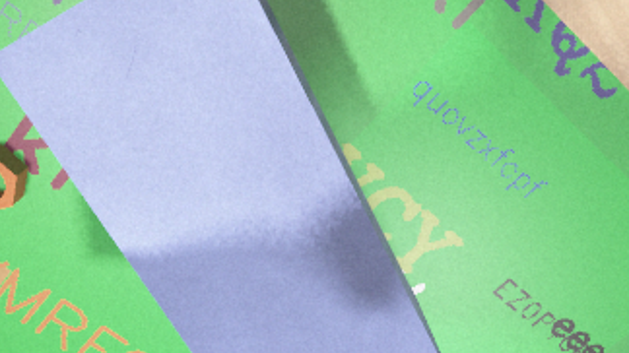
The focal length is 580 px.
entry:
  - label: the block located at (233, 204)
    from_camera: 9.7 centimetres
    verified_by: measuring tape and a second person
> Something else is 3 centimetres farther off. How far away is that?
12.7 centimetres
